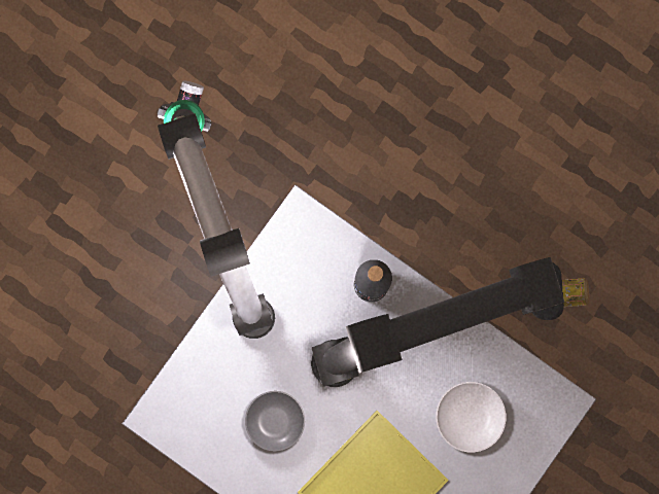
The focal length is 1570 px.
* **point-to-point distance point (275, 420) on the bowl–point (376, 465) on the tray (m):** 0.24
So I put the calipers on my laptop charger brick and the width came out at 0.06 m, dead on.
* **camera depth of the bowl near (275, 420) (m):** 3.38
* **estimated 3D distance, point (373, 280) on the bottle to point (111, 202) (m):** 1.37
